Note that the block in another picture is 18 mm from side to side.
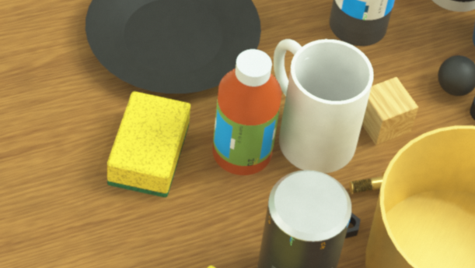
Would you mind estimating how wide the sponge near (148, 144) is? around 58 mm
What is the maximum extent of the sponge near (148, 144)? around 89 mm
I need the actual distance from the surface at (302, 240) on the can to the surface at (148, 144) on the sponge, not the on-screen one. around 208 mm
